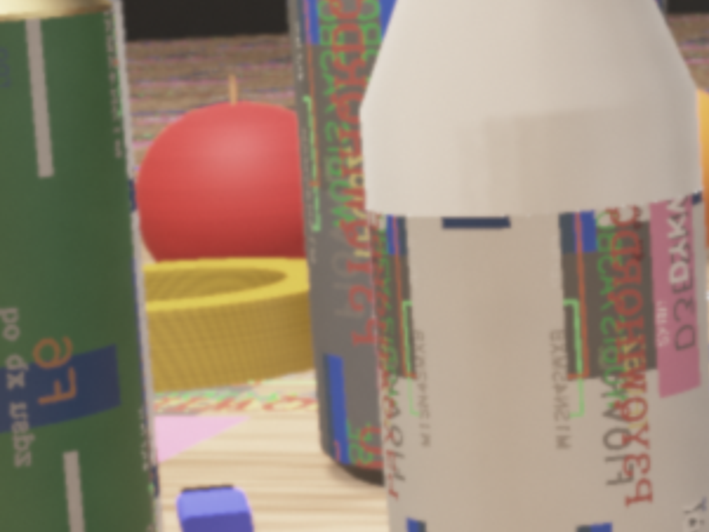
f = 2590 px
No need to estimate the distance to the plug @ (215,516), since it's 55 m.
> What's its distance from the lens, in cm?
It looks closer to 55.1 centimetres, so I'd double-check that 55 m.
